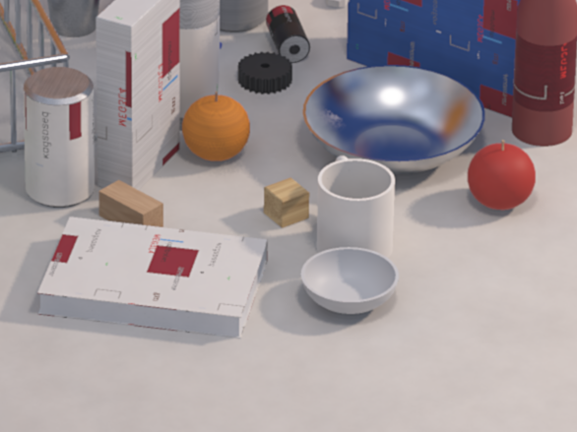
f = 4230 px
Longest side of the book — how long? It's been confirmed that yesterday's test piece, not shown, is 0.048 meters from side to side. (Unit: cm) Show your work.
Depth: about 388.4 cm
Edge pixels: (50, 265), (257, 289)
Apparent span = sqrt((257 - 50)^2 + (289 - 265)^2) = 208 px
Physical span = depth * apparent span / focal length = 388.4 * 208 / 4230 = 19.1 cm
